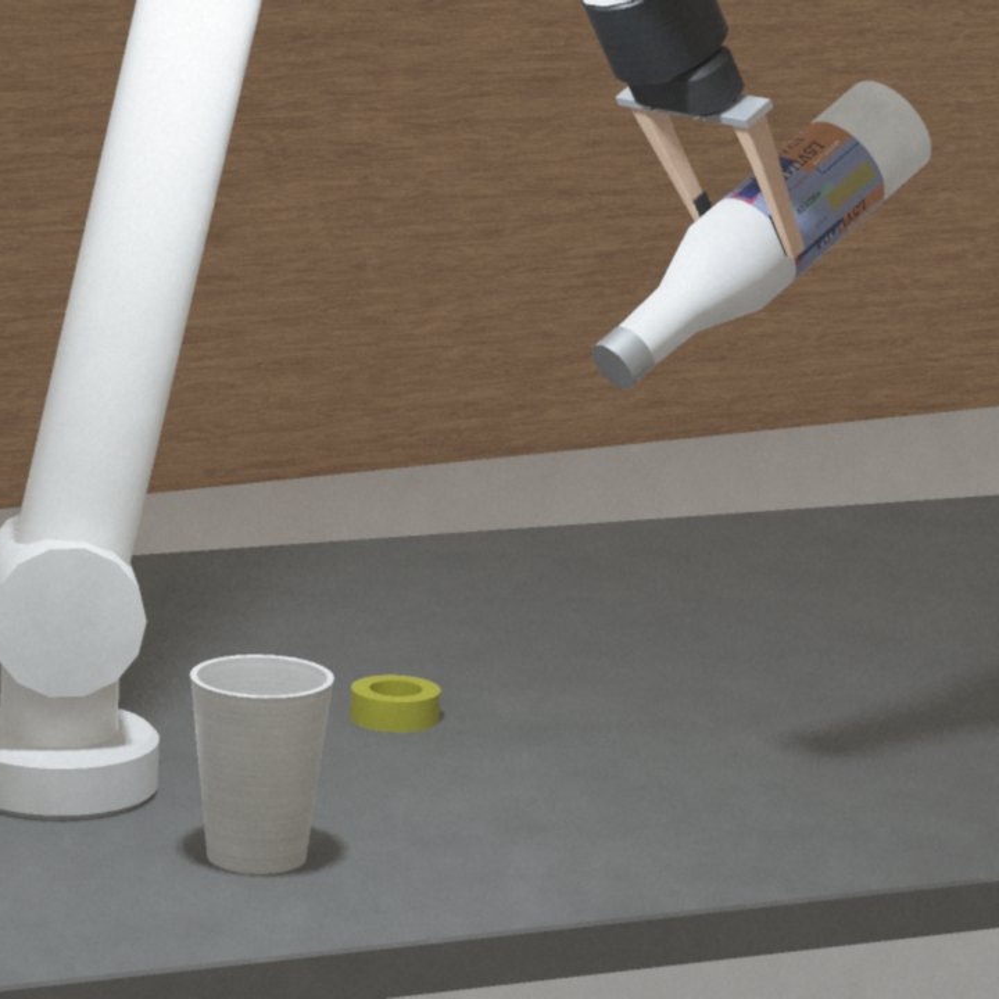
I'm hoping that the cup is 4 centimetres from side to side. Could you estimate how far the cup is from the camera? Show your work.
Physical size: about 6.4 cm
Opposite edges: (199, 764), (319, 764)
Size in pixels = 319 - 199 = 120 px
Focal length: about 3690 px
Depth = focal length * physical size / size in pixels = 3690 * 6.4 / 120 = 196.8 cm
